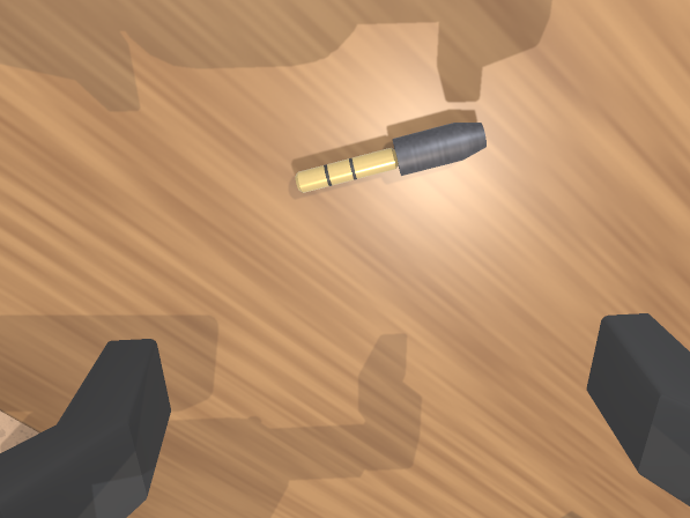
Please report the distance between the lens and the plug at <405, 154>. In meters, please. about 0.173 m
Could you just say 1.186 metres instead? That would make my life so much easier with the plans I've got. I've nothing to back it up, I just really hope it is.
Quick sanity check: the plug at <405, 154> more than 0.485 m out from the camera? no
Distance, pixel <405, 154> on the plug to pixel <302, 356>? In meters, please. about 0.085 m
